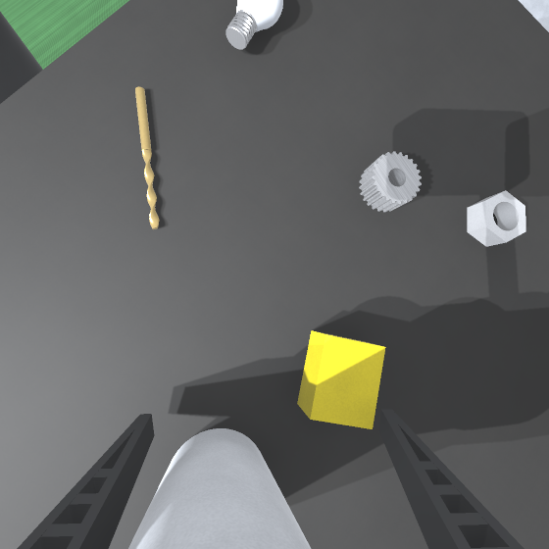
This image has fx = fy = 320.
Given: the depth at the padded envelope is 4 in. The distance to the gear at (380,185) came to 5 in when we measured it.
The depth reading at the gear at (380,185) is 5 in.
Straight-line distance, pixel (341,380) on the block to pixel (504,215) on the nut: 4 in.
